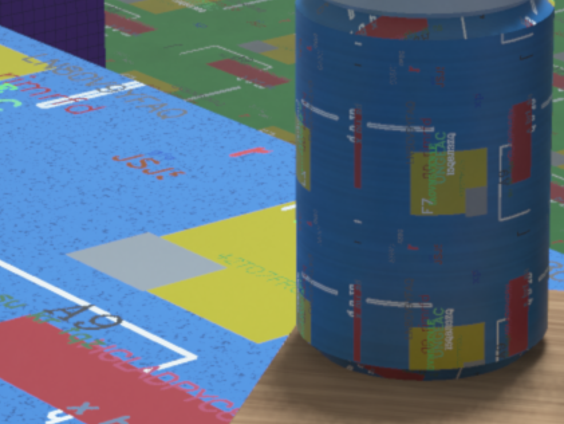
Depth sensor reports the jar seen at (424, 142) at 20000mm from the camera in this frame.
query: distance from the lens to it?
It looks closer to 1067mm, so I'd double-check that 20000mm.
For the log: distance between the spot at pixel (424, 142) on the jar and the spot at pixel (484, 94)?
about 22mm
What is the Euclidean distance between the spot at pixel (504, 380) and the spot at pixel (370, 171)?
about 78mm
